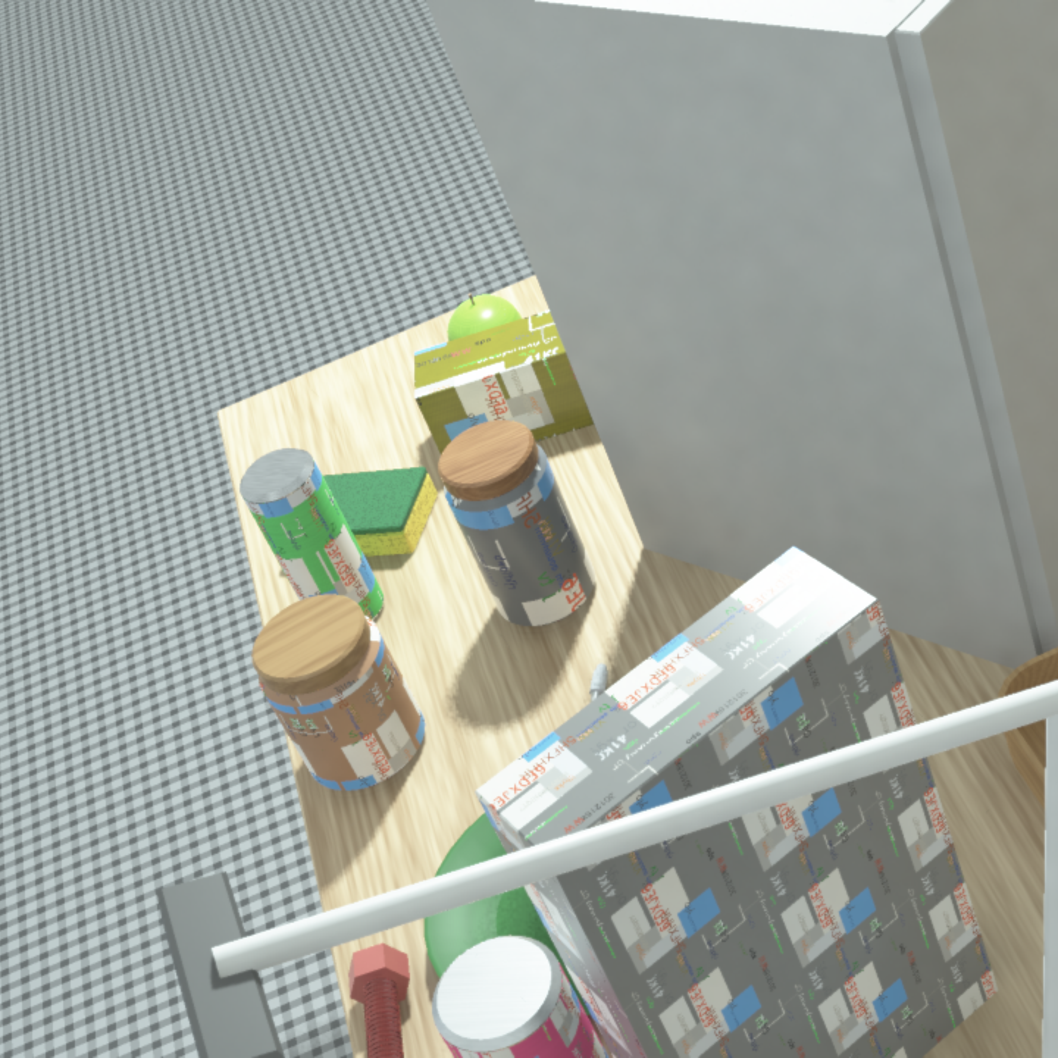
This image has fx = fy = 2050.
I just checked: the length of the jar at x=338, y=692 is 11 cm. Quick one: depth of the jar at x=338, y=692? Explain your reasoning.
Real size ≈ 11.0 cm (as stated)
Opposite edges: (290, 604), (382, 779)
Size in the image = sqrt((382 - 290)^2 + (779 - 604)^2) = 198 px
Depth = focal length * real size / size in the image = 2050 * 11.0 / 198 = 113.9 cm
